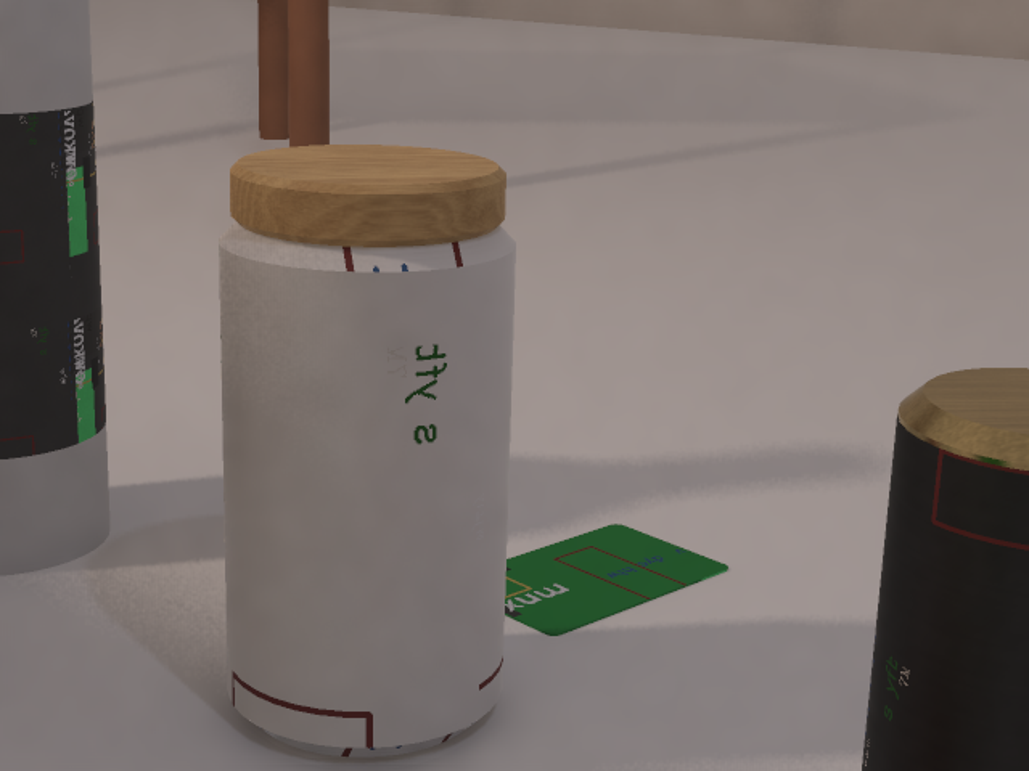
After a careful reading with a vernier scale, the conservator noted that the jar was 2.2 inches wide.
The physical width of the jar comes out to 2.2 inches.
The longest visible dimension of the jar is 4.8 inches.
